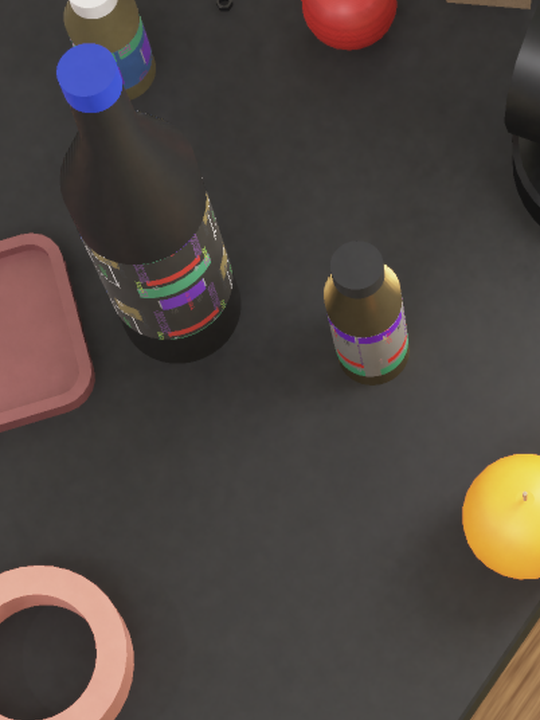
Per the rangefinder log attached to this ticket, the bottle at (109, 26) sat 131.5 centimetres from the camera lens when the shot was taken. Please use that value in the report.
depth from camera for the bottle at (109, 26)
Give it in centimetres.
131.5 centimetres.
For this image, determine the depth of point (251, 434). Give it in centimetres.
129.3 centimetres.
